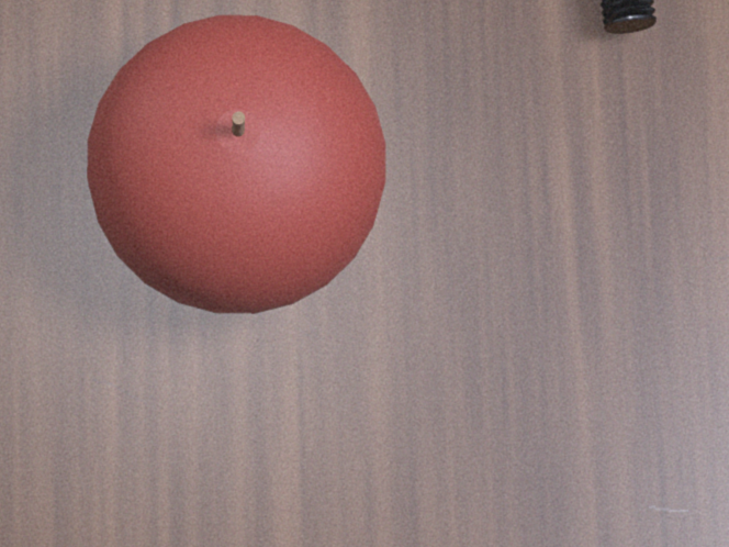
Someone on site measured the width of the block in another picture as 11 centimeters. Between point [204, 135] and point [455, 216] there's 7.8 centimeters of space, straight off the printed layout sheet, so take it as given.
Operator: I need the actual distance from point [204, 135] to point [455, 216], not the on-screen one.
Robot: 7.8 centimeters
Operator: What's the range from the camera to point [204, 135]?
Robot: 55.4 centimeters
